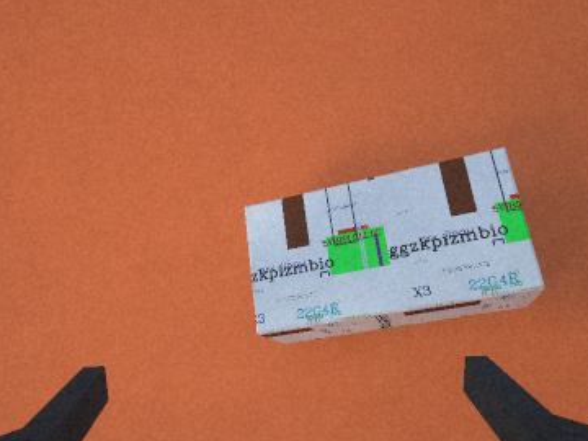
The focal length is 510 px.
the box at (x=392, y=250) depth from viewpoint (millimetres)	156
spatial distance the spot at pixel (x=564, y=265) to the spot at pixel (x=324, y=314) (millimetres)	84
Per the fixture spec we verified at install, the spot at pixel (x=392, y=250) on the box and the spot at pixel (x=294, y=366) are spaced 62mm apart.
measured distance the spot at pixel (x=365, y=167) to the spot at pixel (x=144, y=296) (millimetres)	107
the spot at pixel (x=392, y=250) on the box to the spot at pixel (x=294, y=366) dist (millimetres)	62
